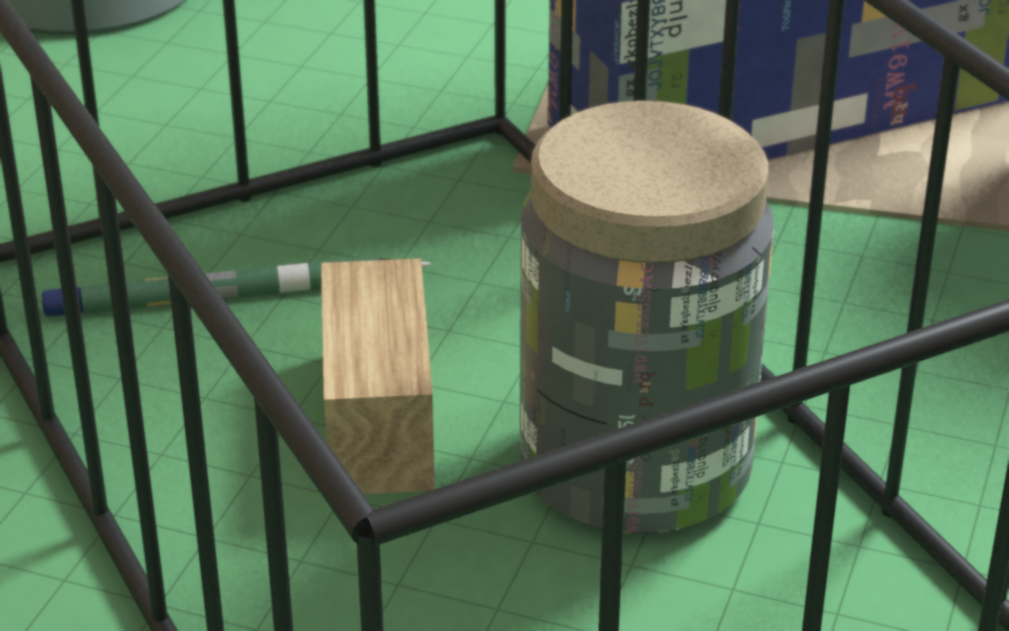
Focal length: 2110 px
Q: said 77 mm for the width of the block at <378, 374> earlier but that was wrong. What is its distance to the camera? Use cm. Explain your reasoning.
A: Real size ≈ 3.1 cm
Opposite edges: (324, 379), (430, 374)
Apparent size = √((430 − 324)² + (379 − 374)²) = 106 px
Distance from the camera = focal length × real size / apparent size = 2110 × 3.1 / 106 = 61.7 cm
